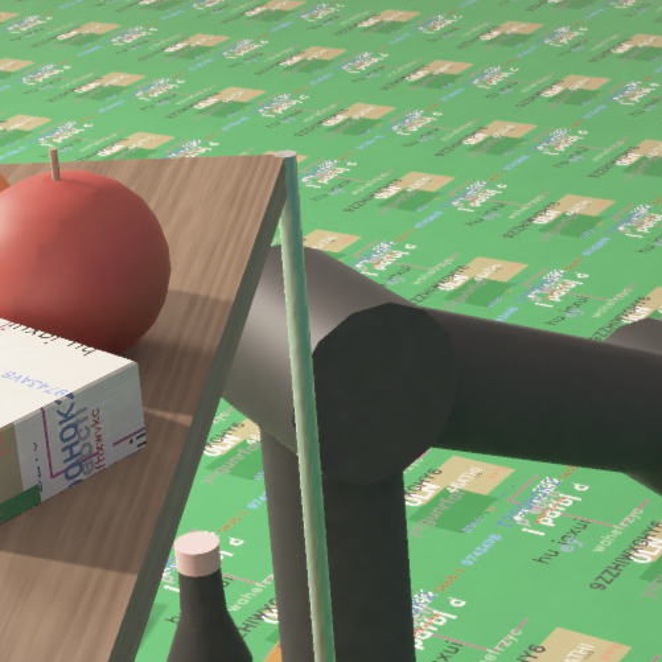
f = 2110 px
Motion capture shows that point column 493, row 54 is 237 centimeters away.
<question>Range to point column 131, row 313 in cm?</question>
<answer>47.9 centimeters</answer>
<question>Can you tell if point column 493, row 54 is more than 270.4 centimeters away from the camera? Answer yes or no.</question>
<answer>no</answer>
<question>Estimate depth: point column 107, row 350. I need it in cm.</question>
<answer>48.3 centimeters</answer>
